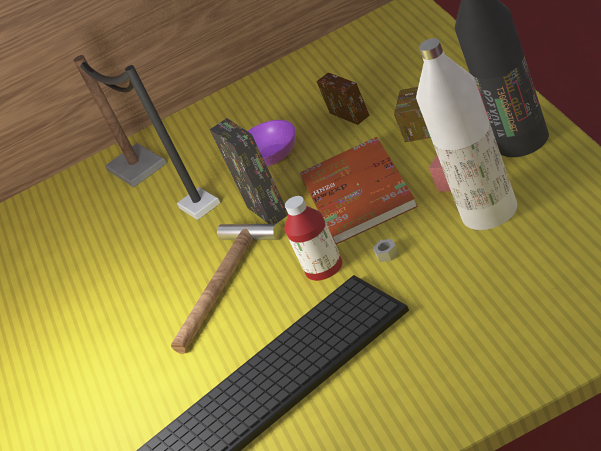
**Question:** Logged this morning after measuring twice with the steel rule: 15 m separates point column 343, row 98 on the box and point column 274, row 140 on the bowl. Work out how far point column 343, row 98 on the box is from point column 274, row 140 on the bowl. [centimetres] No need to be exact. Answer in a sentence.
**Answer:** It looks closer to 15 cm, so I'd double-check that 15 m.

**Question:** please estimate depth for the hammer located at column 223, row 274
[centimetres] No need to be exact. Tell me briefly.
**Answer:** Somewhere near 227 cm.

